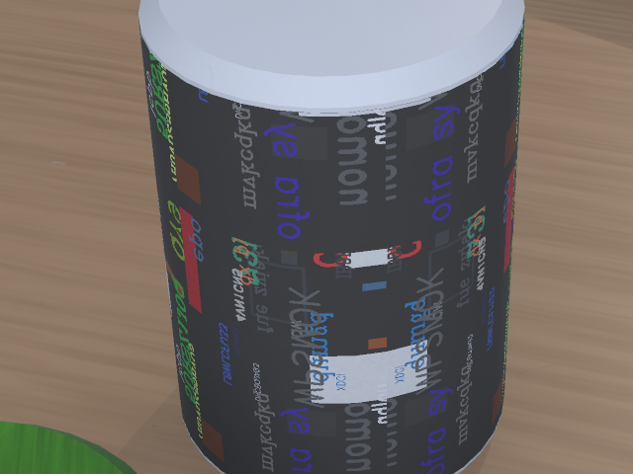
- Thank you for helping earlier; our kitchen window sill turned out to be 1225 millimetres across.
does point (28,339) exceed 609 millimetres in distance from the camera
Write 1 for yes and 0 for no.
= 0
